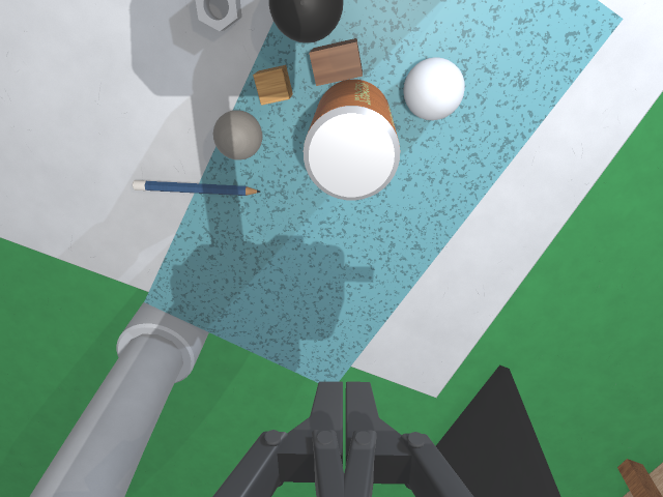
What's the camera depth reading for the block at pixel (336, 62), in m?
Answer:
Roughly 0.372 m
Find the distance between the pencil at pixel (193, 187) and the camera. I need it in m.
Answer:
Roughly 0.46 m
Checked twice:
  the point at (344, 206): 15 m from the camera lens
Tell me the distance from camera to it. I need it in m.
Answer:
15 m can't be right. It looks like about 0.471 m.
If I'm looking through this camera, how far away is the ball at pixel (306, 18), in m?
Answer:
Roughly 0.345 m
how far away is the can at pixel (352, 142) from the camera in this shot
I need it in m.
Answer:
Roughly 0.318 m
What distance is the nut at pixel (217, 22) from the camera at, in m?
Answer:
Roughly 0.385 m
